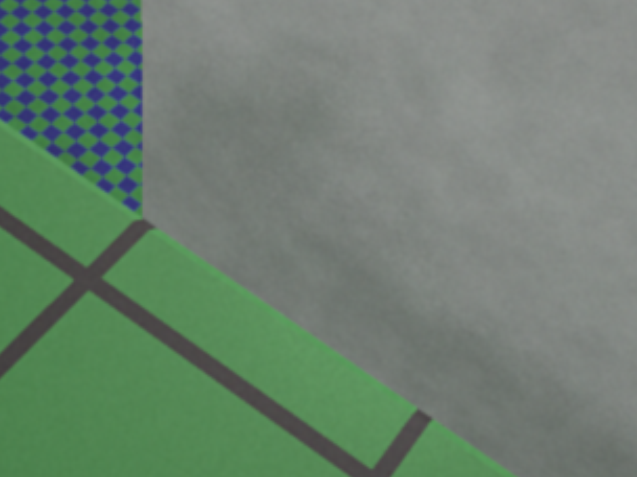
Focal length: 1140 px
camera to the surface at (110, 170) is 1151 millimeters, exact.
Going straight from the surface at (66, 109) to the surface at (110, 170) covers 87 millimeters.
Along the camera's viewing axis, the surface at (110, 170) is 1151 millimeters out.
